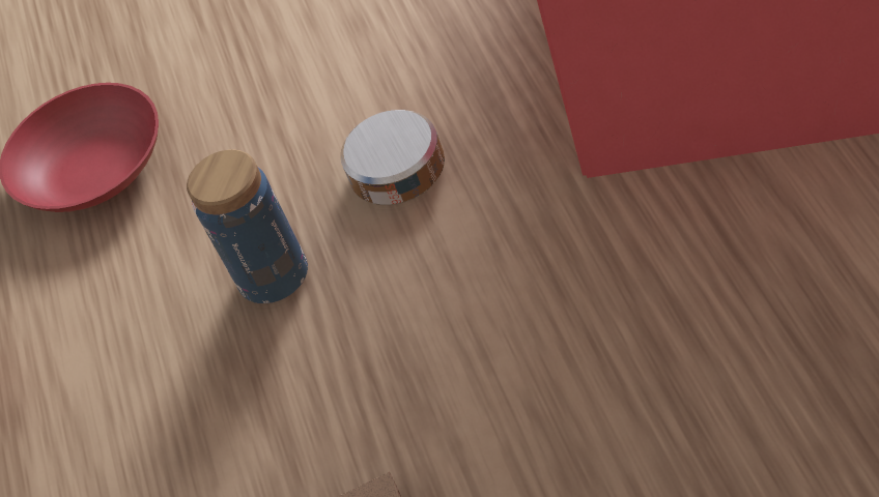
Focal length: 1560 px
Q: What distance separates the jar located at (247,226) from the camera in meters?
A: roughly 1.2 m
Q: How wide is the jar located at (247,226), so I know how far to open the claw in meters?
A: roughly 0.06 m
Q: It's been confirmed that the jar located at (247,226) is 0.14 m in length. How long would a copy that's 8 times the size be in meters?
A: 1.12 m
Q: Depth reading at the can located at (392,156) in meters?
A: roughly 1.35 m
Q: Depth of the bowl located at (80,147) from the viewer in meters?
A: roughly 1.5 m
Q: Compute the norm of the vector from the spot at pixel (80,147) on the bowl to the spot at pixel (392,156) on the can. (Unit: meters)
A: roughly 0.34 m
